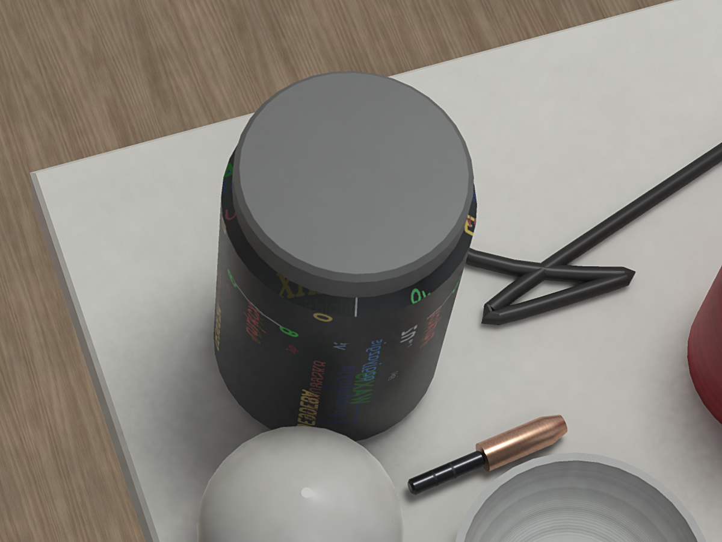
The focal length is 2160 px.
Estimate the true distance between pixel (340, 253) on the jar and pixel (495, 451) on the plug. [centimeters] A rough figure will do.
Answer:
14cm.
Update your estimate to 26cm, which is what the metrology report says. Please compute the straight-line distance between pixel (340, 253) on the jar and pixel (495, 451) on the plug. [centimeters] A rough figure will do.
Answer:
26cm.
